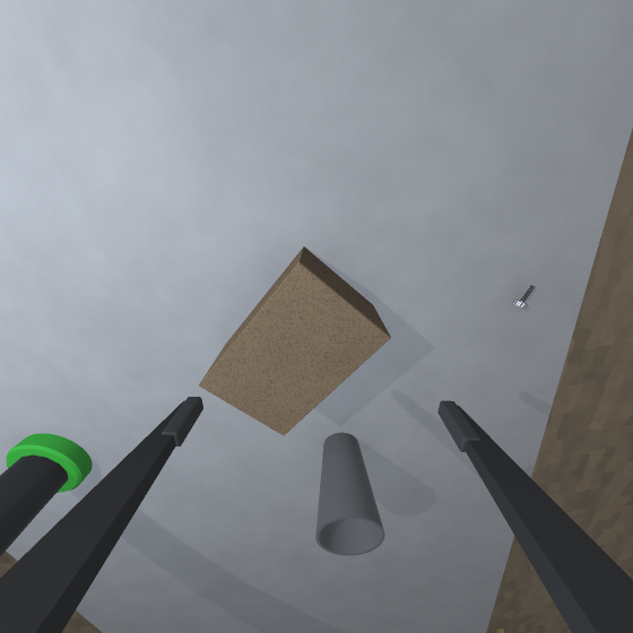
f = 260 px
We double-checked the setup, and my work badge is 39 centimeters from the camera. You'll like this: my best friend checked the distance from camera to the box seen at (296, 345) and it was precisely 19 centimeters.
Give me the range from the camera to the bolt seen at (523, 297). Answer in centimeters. The distance from the camera to the bolt seen at (523, 297) is 23.8 centimeters.
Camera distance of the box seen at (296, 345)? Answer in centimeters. The camera depth at the box seen at (296, 345) is 19 centimeters.
